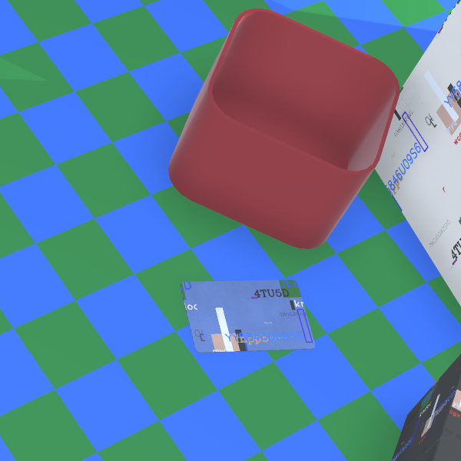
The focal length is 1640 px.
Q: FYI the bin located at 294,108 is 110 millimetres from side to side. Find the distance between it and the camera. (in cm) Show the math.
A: Actual size = 11.0 cm (from the question)
Opposite edges: (199, 90), (372, 170)
Size in the image = sqrt((372 - 199)^2 + (170 - 90)^2) = 191 px
Distance from the camera = focal length * actual size / size in the image = 1640 * 11.0 / 191 = 94.5 cm
